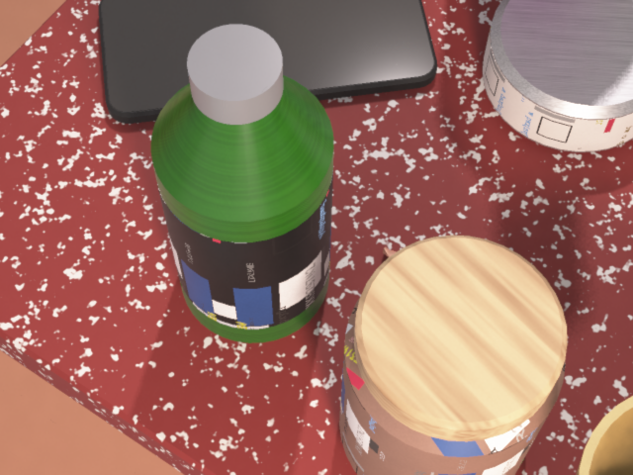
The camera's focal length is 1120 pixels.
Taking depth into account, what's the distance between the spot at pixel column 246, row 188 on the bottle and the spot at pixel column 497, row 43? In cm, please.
roughly 18.3 cm

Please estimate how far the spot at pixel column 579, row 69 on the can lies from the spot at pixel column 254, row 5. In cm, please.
roughly 15.9 cm

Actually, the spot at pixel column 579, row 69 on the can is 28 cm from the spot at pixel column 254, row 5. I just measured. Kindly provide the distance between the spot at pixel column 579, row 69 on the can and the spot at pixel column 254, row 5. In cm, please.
28 cm

